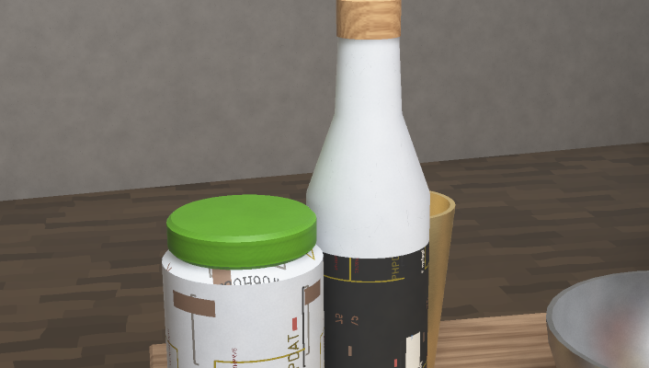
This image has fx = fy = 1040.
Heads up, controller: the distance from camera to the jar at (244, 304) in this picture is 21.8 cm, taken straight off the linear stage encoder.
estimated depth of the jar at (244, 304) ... 21.8 cm.
